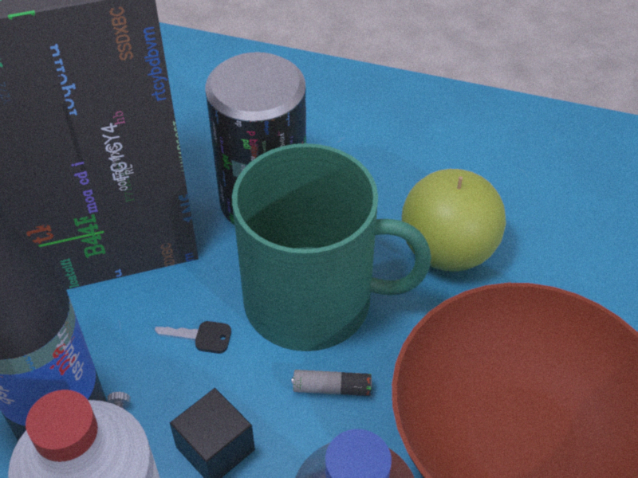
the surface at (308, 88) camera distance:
30.5 inches
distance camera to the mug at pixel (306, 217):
25.1 inches
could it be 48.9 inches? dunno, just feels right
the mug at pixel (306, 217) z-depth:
25.1 inches
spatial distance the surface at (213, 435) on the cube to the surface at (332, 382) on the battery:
3.4 inches
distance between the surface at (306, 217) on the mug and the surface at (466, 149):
6.6 inches
